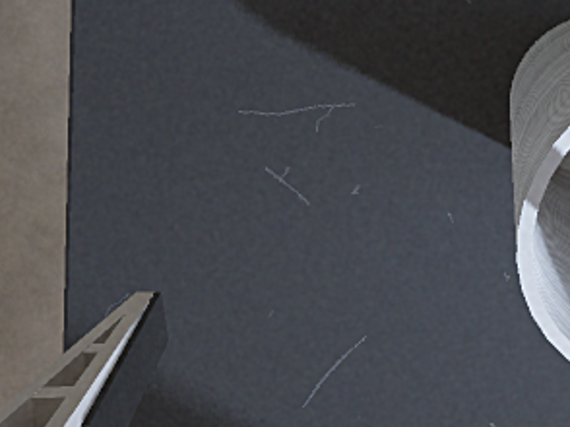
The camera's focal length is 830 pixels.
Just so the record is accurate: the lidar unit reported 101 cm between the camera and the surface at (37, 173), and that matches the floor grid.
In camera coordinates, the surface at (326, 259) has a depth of 25 cm.
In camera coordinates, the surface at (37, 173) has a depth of 101 cm.
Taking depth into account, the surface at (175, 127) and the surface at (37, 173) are 81 cm apart.
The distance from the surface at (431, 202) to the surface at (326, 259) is 4 cm.
